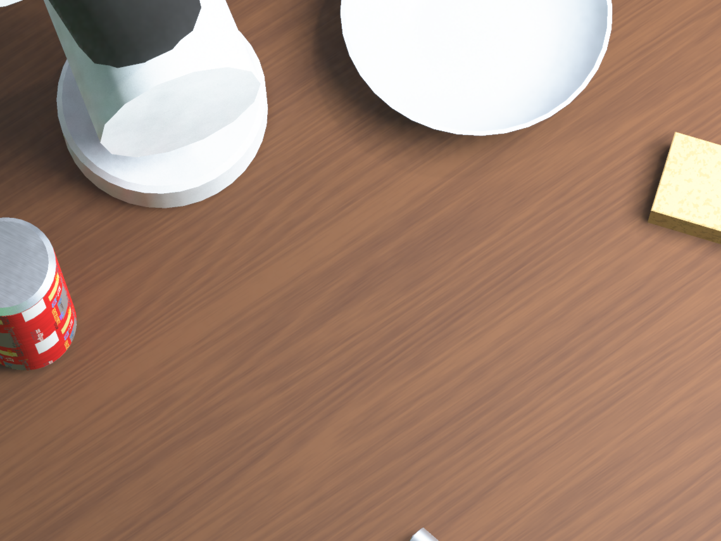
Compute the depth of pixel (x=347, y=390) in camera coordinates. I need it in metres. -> 1.64
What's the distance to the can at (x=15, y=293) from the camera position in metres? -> 1.54
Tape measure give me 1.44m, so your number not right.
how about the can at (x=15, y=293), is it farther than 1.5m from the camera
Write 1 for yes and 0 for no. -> 0
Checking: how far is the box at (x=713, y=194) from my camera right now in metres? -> 1.56
